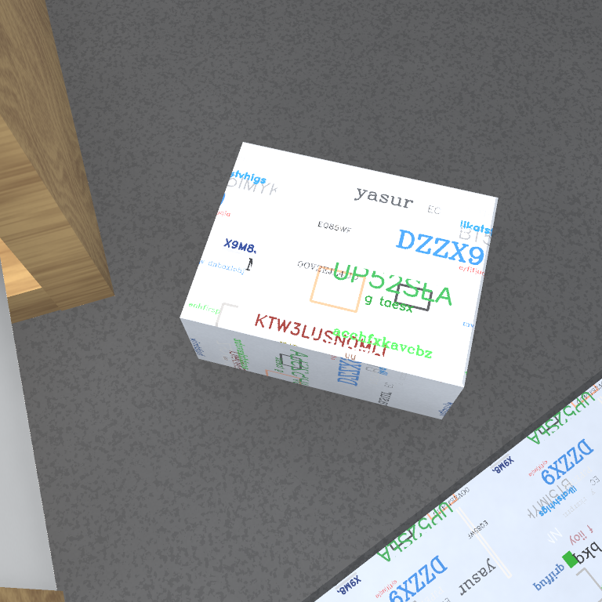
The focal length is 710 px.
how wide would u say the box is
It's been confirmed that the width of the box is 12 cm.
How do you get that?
True span = 12.0 cm (given)
No estimate is needed, so the answer is 12.0 cm.
